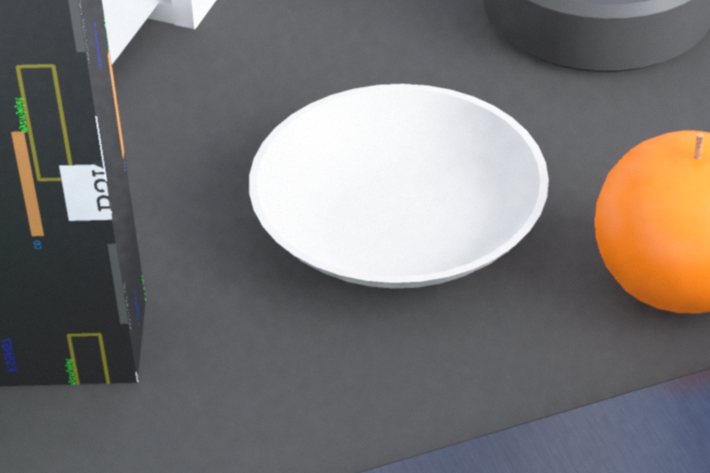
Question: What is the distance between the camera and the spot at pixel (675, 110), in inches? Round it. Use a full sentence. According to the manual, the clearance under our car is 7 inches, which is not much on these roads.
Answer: Relative to the camera, the spot at pixel (675, 110) sits at a depth of 30 inches.

